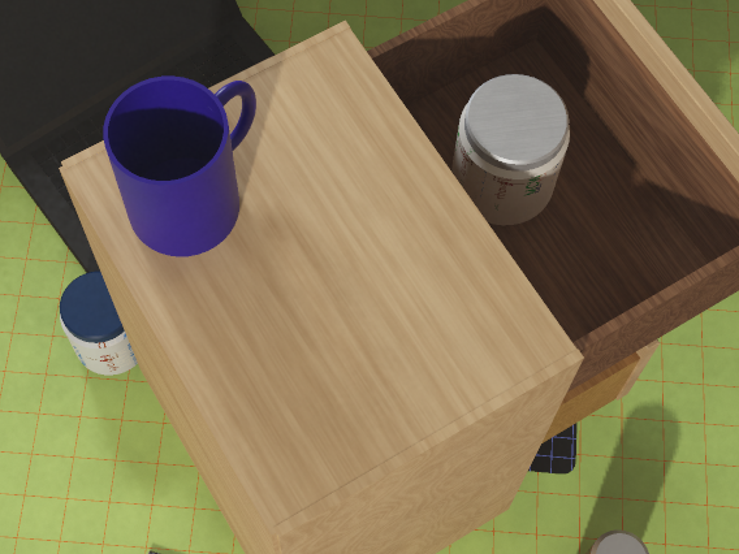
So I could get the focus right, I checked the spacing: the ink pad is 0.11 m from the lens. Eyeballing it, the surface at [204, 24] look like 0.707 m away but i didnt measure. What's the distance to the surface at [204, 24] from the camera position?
around 1.518 m
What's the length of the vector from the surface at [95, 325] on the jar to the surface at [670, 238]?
around 0.547 m
